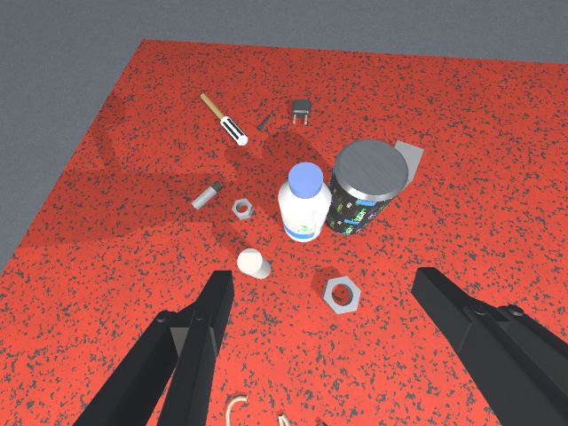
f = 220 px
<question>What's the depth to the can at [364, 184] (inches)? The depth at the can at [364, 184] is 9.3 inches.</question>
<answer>9.3 inches</answer>
